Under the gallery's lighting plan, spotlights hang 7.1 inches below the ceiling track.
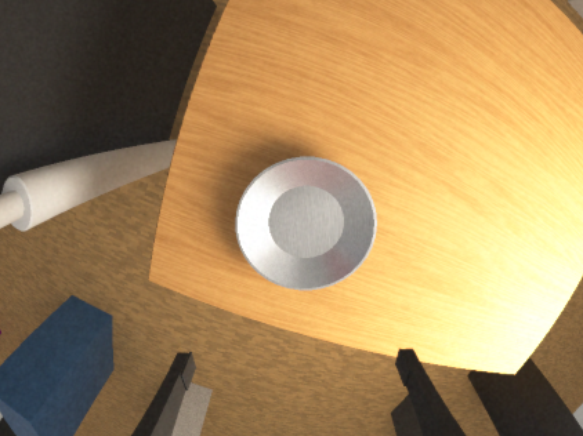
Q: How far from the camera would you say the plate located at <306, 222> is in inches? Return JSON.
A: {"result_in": 12.8}
